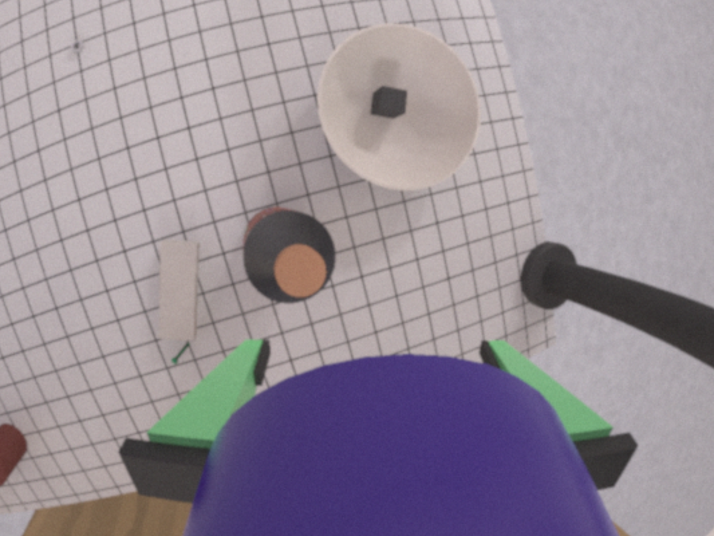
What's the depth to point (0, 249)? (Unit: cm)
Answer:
Depth: 36 cm.
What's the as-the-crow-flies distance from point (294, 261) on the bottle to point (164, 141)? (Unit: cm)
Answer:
About 25.1 cm apart.
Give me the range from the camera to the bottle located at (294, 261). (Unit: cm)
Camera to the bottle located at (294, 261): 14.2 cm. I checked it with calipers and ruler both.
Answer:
14.2 cm, going by the figure you gave.
